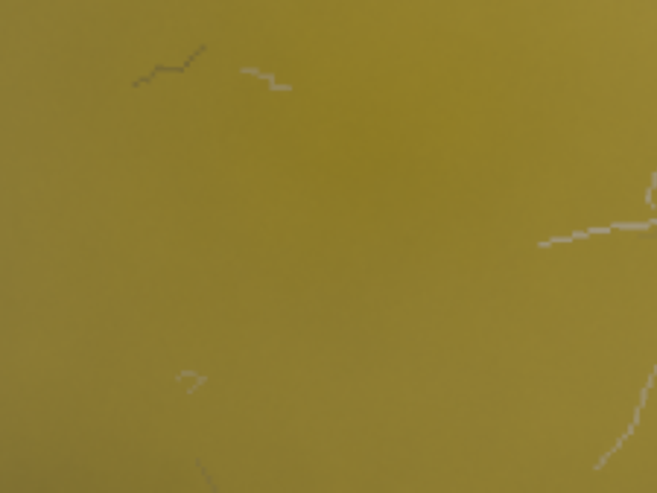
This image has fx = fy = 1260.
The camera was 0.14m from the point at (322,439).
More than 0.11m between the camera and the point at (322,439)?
Yes.

